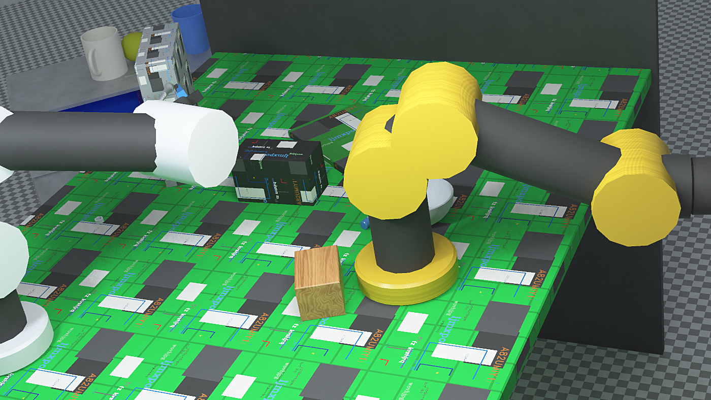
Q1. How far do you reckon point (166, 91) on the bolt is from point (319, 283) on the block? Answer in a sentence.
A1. In the real scene, point (166, 91) on the bolt and point (319, 283) on the block are separated by 0.45 meters, point to point.

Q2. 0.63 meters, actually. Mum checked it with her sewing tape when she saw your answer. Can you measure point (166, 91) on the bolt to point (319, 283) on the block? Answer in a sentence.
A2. The segment joining point (166, 91) on the bolt and point (319, 283) on the block has a length of 0.63 meters.

